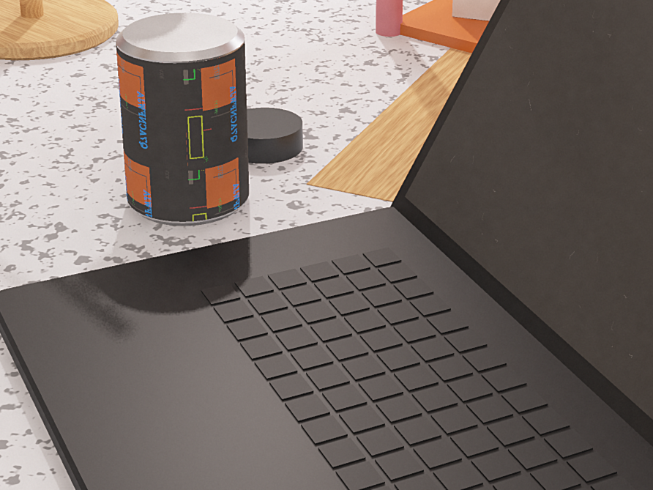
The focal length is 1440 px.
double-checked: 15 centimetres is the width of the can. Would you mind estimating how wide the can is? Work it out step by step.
Real size = 15.0 cm (given)
There's nothing to calculate: the width is 15.0 cm.
